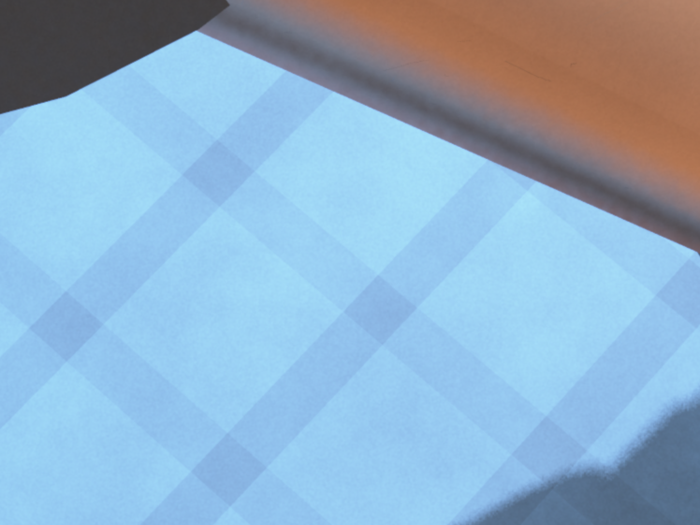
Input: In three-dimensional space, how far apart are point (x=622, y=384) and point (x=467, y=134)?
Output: about 26.3 cm
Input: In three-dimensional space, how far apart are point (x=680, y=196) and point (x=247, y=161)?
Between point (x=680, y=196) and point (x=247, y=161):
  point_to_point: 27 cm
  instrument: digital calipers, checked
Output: 27 cm
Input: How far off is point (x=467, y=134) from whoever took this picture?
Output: about 31.5 cm
